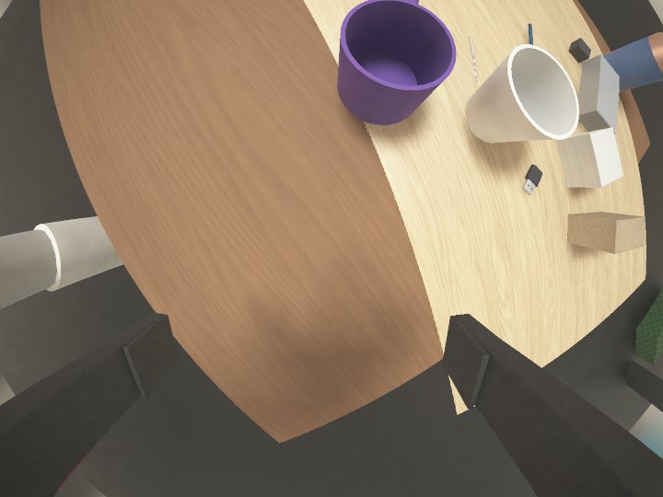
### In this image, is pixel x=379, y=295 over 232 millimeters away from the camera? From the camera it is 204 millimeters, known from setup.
nope

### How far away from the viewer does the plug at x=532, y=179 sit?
The depth is 180 millimeters.

